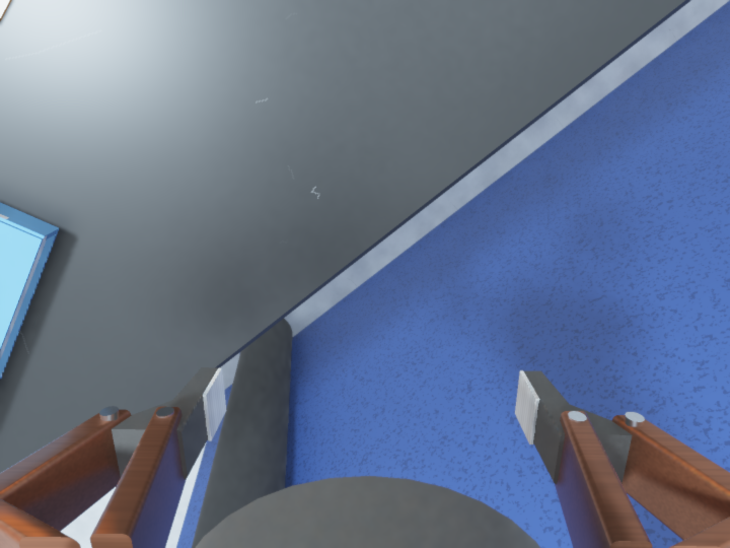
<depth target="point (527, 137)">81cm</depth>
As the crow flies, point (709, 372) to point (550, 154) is 51cm.
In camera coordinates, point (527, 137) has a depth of 81cm.
